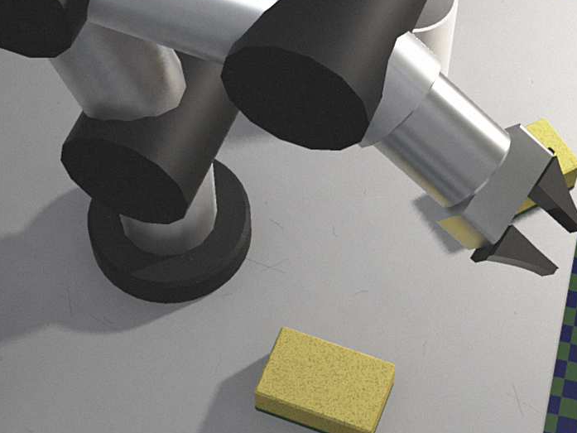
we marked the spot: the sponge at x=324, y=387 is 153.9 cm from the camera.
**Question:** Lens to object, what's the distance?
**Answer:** The answer is 153.9 cm.

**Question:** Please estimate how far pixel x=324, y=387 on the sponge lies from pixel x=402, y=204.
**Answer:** 26.9 cm

